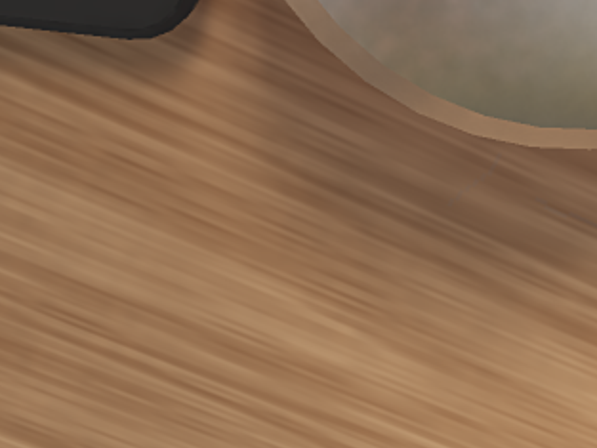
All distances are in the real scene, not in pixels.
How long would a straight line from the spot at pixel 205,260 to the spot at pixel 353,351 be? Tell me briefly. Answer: Roughly 2.9 centimetres in a straight line.
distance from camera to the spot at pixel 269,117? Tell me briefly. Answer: That's 17.1 centimetres.
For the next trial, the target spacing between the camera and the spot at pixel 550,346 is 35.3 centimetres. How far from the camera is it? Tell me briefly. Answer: The depth is 18.2 centimetres.
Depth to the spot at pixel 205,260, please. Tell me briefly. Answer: Approximately 18.2 centimetres.
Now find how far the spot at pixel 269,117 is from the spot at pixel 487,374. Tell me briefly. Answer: Close to 5.7 centimetres.
